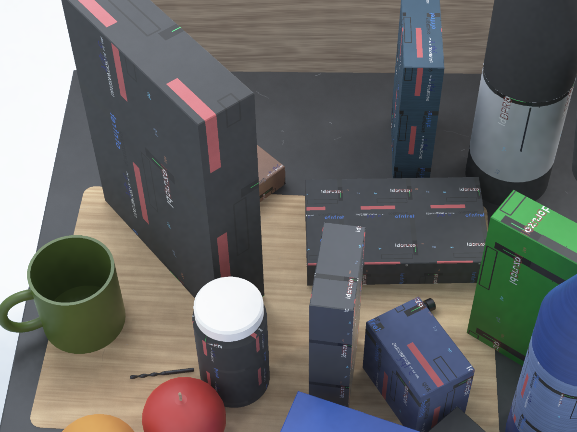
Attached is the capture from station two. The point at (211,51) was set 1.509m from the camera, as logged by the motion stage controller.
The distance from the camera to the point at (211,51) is 1.509m.
